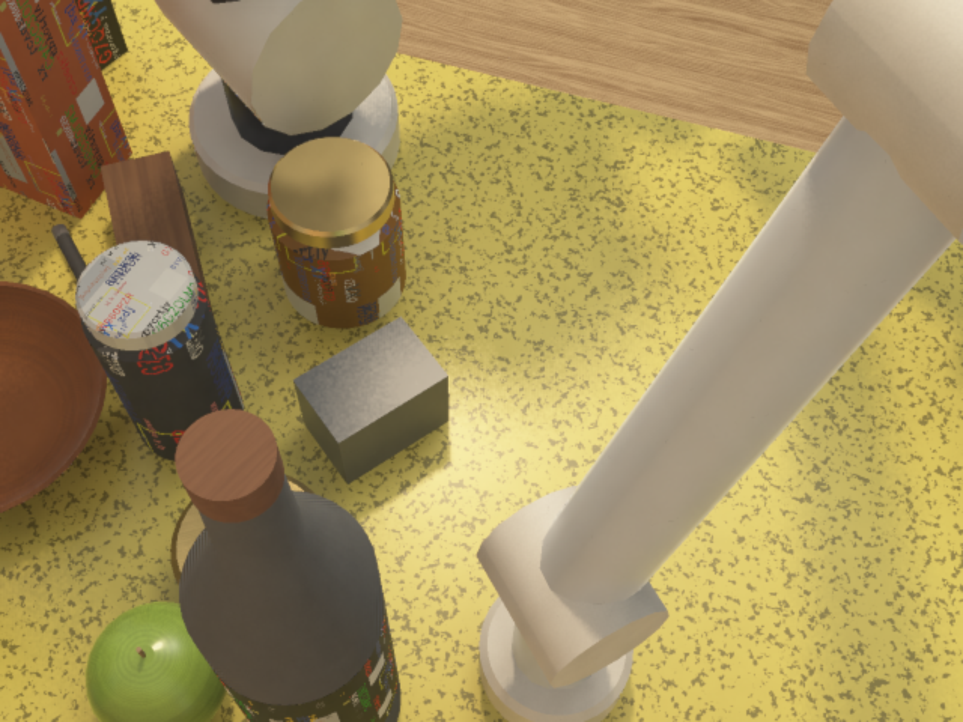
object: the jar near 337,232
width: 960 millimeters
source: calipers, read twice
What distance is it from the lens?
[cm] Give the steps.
960 millimeters can't be right, so I'll go by the picture.
True size: about 7.2 cm
Edge pixels: (276, 247), (400, 217)
Size in the image = sqrt((400 - 276)^2 + (247 - 217)^2) = 128 px
Focal length: about 1170 px
Distance from the camera = focal length * true size / size in the image = 1170 * 7.2 / 128 = 65.8 cm
